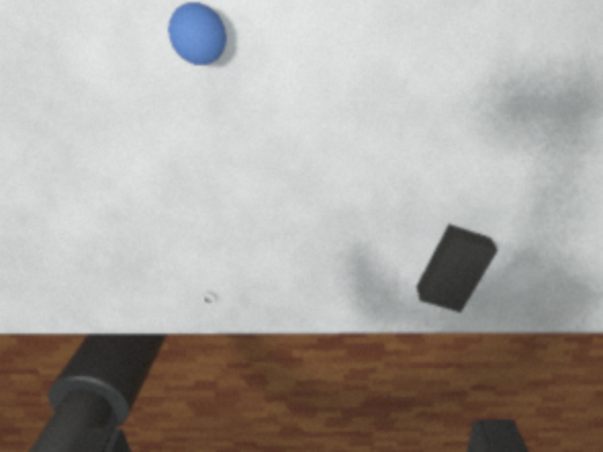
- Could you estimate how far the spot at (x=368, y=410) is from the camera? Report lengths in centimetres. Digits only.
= 146.4
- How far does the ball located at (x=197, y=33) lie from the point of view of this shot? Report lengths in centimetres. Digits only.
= 34.5
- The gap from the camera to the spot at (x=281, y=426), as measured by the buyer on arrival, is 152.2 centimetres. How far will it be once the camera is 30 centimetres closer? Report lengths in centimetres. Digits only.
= 122.2
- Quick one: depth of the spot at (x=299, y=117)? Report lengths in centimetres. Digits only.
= 40.2
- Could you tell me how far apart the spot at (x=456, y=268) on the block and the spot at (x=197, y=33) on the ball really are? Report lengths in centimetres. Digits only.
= 27.8
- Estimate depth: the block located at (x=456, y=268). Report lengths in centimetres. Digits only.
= 42.1
